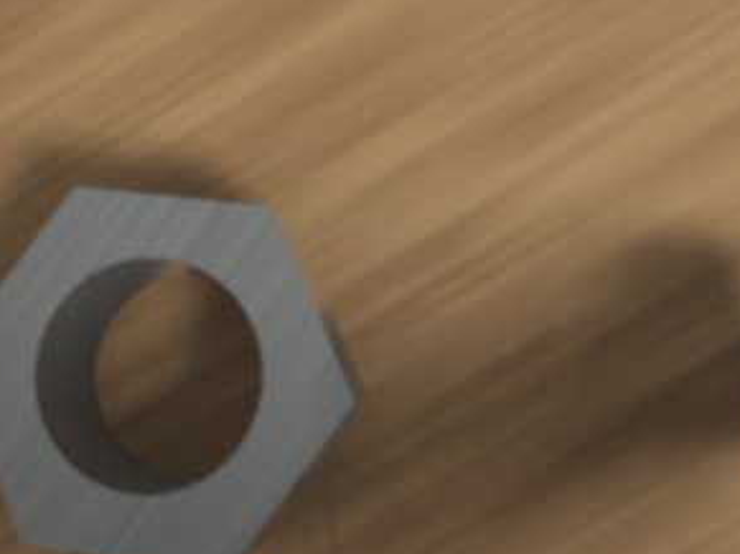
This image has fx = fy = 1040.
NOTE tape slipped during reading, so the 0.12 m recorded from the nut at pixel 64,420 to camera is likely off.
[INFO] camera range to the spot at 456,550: 0.1 m
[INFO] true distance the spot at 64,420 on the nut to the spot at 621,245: 0.06 m
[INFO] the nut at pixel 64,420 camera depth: 0.1 m
